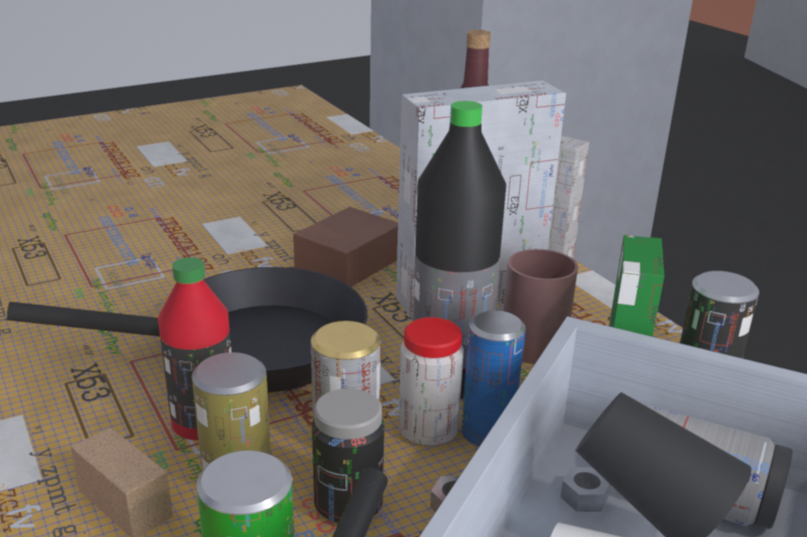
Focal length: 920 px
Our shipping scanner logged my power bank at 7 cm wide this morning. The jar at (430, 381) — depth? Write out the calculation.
True span ≈ 5.8 cm
Endpoints: (400, 380), (460, 382)
Span in the image = √((460 − 400)² + (382 − 380)²) = 60 px
Distance from the camera = focal length × true span ÷ span in the image = 920 × 5.8 ÷ 60 = 88.9 cm
